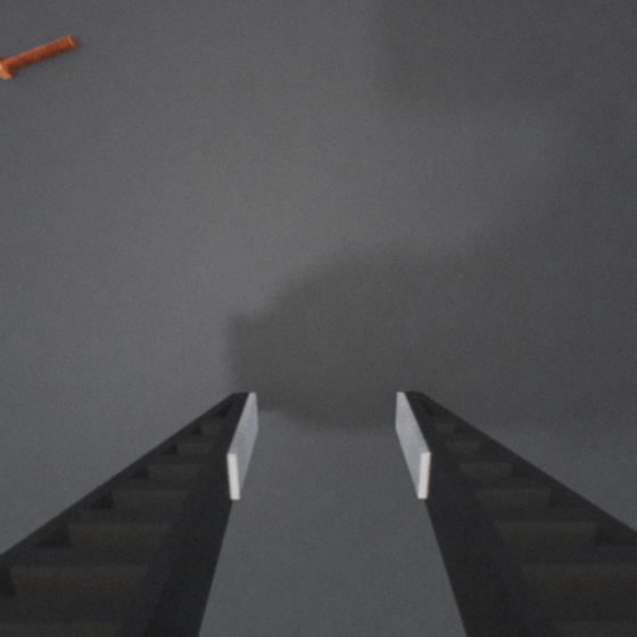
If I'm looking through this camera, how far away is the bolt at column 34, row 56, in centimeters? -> 11.1cm
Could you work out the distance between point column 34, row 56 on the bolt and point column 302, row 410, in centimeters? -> 12.7cm
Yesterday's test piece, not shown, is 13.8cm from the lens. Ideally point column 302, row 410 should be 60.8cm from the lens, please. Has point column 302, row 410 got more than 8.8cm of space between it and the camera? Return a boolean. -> true
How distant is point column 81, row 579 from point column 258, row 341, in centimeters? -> 8cm
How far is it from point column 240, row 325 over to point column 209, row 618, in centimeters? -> 11.9cm
